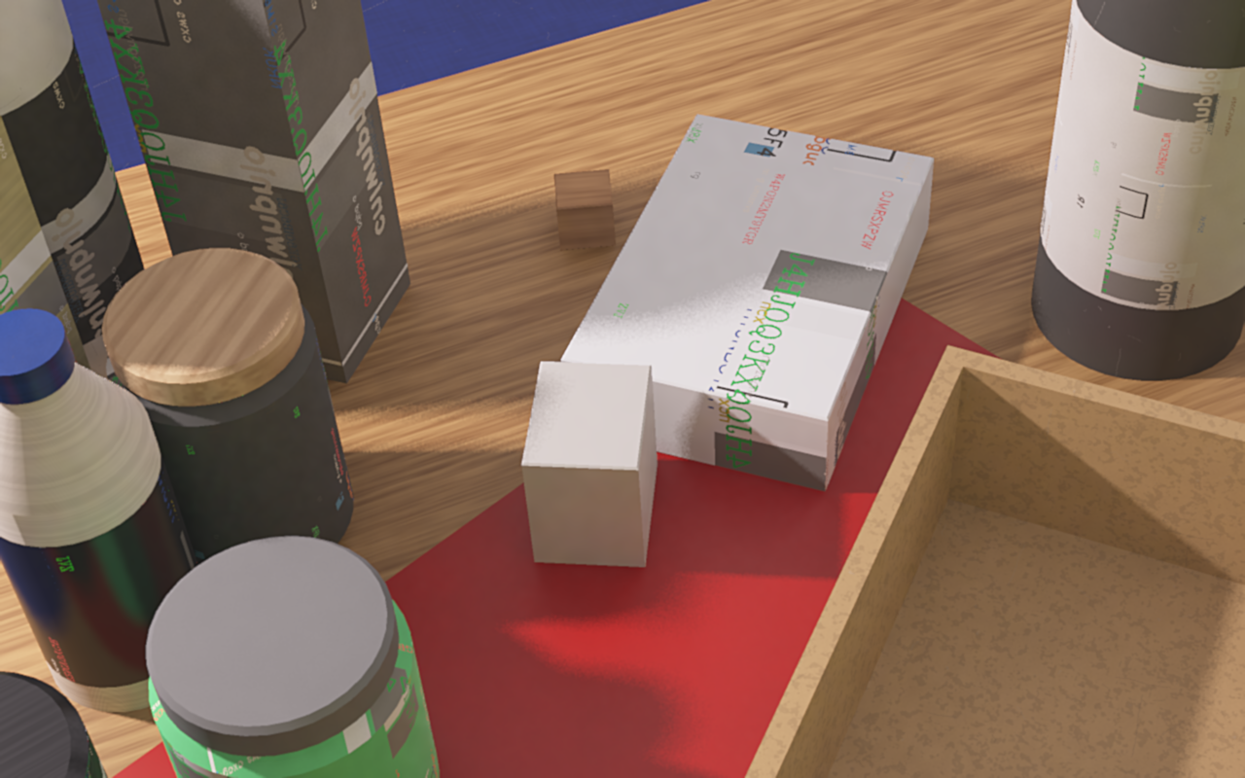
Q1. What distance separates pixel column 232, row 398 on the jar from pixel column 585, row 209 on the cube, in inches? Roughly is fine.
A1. approx. 9 inches

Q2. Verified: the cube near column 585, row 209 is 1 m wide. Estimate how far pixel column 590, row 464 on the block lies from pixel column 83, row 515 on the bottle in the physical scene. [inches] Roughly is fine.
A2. approx. 7 inches

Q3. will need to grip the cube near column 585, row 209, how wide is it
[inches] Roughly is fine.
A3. It looks closer to 1 inch, so I'd double-check that 1 m.

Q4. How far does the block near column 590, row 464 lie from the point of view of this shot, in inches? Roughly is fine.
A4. approx. 27 inches

